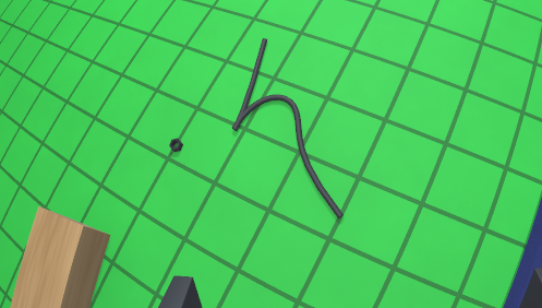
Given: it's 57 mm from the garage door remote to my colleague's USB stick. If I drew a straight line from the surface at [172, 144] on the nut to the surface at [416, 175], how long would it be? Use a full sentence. In the real scene, the surface at [172, 144] on the nut and the surface at [416, 175] are separated by 195 mm, point to point.
